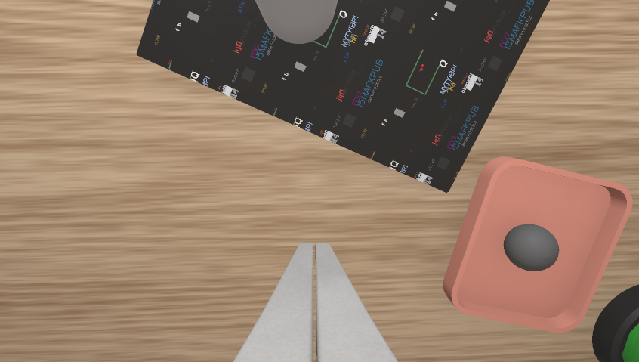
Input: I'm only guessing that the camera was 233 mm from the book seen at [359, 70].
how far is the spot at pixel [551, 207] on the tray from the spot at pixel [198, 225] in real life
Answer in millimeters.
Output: About 266 mm.
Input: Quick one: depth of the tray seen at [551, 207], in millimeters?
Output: About 241 mm.
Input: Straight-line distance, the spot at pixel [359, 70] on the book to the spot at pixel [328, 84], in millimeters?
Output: About 21 mm.
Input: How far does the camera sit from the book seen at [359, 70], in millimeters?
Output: About 199 mm.
